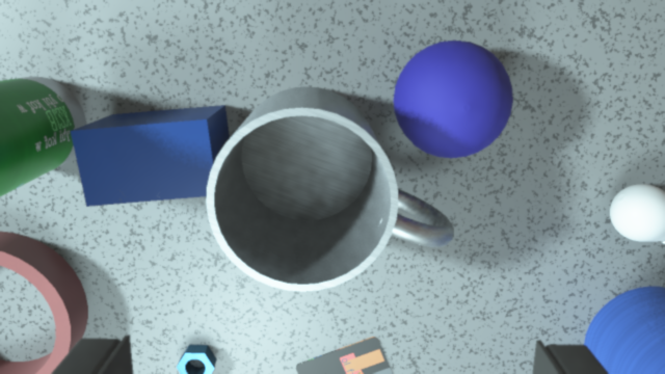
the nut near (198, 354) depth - 33 cm.
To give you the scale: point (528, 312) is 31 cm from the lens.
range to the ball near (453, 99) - 23 cm.
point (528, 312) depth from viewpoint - 31 cm.
